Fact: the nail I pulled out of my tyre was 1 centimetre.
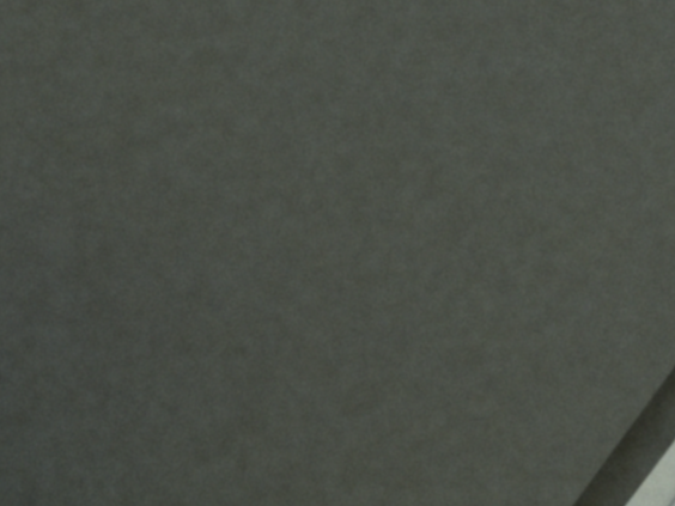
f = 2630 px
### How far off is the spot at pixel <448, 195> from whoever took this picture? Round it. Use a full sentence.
Seen from the camera, the spot at pixel <448, 195> lies at a depth of 70 centimetres.

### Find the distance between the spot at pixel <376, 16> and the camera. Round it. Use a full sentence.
Relative to the camera, the spot at pixel <376, 16> sits at a depth of 67 centimetres.

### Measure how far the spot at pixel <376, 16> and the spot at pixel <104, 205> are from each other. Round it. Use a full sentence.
The segment joining the spot at pixel <376, 16> and the spot at pixel <104, 205> has a length of 11 centimetres.

